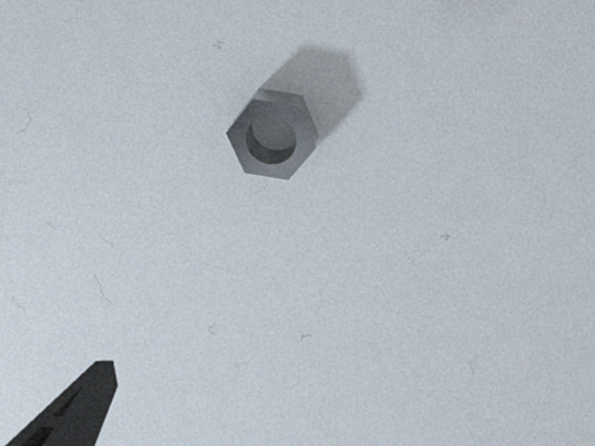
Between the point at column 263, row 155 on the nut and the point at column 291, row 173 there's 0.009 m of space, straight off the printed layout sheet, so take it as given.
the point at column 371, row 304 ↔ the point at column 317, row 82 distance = 0.065 m.
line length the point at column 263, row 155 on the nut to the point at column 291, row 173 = 0.009 m.
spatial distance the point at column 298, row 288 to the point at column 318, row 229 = 0.019 m.
